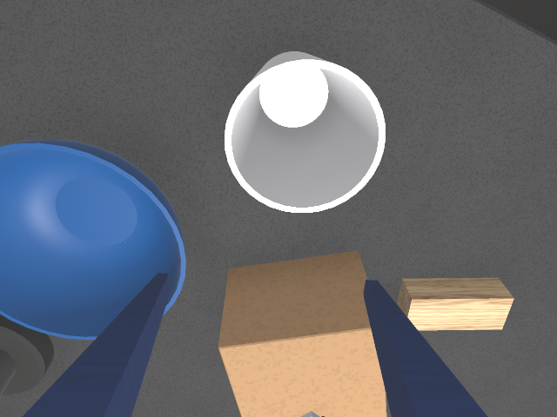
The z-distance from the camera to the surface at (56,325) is 0.28 meters.
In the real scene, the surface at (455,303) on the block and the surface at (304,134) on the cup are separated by 0.18 meters, point to point.
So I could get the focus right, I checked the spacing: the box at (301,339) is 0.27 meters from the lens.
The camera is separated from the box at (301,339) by 0.27 meters.
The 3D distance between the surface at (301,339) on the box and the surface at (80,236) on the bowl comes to 0.19 meters.
